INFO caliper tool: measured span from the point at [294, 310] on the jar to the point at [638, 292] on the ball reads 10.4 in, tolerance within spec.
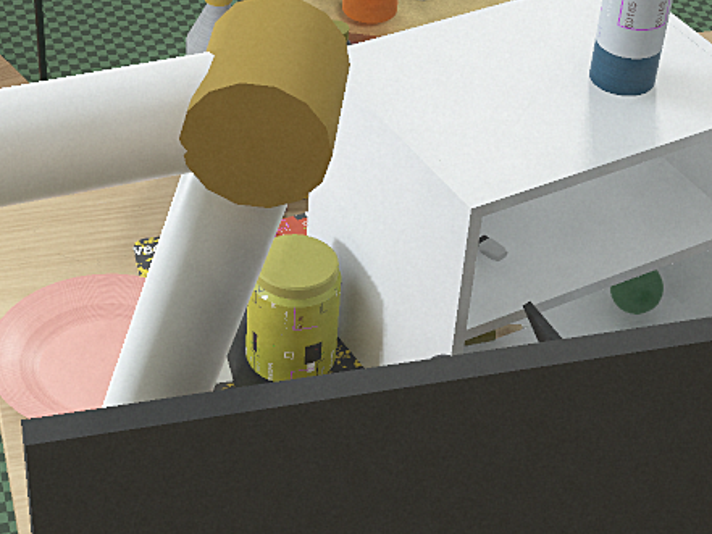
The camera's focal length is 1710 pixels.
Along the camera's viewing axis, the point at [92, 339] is 48.3 in out.
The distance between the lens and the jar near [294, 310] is 45.6 in.
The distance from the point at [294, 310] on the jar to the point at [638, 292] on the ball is 10.4 in.
